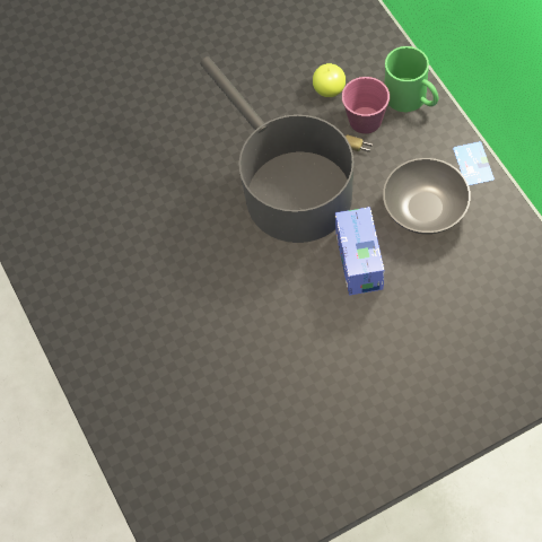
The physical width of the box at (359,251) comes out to 0.2ft.
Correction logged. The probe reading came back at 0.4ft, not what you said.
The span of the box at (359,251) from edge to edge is 0.4ft.
